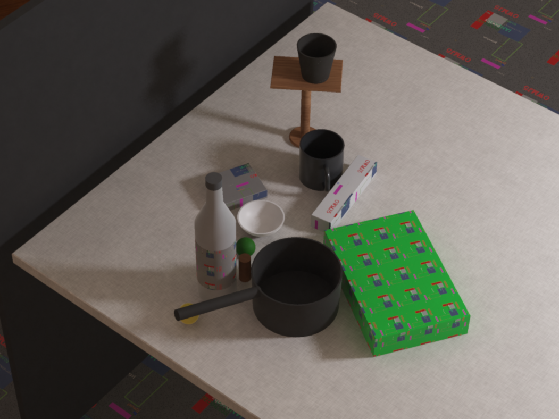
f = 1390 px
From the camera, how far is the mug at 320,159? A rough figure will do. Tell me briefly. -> The camera sees the mug at 320,159 at a depth of 2.8 m.
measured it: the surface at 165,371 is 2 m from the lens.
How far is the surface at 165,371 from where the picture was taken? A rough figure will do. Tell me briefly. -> The surface at 165,371 has a depth from the camera of 2 m.
